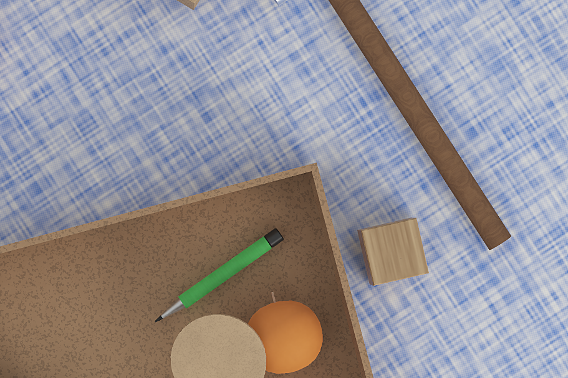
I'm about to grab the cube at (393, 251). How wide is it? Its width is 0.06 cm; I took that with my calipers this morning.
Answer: 0.06 cm can't be right. It looks like about 0.06 m.
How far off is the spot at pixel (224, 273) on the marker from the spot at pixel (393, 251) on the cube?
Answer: about 0.16 m
